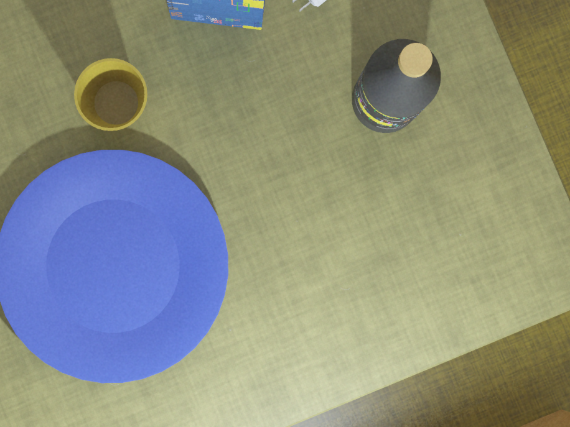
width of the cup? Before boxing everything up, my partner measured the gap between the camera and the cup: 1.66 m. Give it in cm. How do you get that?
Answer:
Depth ≈ 166.0 cm (as stated)
Endpoints: (84, 120), (135, 69)
Span in pixels = √((135 − 84)² + (120 − 69)²) = 72 px
Focal length ≈ 1530 px
Physical span = depth × span in pixels ÷ focal length = 166.0 × 72 ÷ 1530 = 7.8 cm
